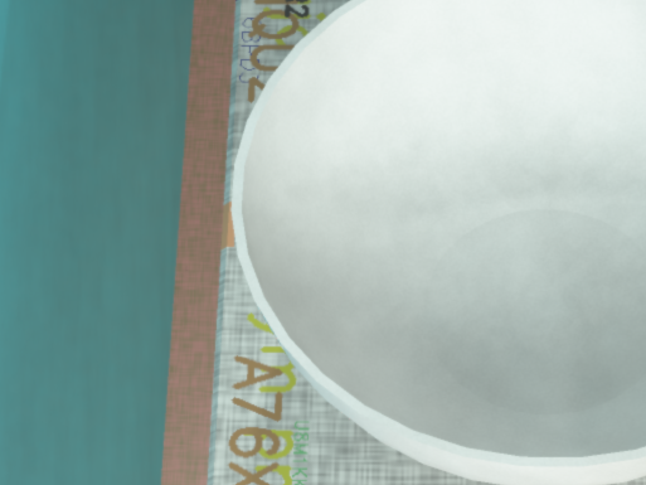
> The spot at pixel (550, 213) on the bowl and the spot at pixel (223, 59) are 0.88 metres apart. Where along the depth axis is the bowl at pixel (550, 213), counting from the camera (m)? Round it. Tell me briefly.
1 metre from the camera.
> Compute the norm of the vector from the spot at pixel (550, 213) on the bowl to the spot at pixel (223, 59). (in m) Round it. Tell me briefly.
Using the given value, 0.88 metres.
